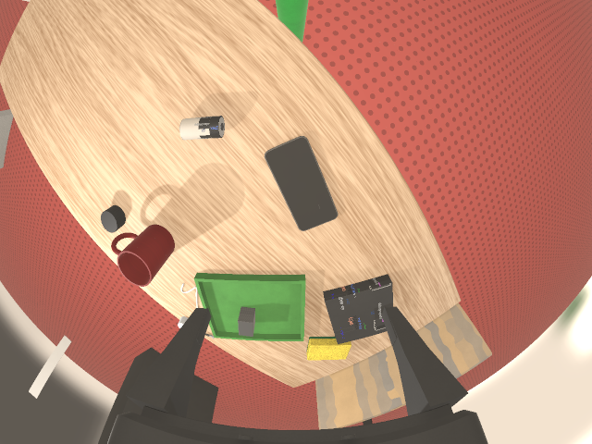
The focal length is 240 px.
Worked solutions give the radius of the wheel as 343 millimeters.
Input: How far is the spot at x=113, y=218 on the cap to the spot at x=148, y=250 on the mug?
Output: Just about 119 millimeters.
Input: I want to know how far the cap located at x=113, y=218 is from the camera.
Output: It's 350 millimeters away.
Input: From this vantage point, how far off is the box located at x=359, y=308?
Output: 442 millimeters from the camera.
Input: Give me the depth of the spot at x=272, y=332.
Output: 508 millimeters, roughly.
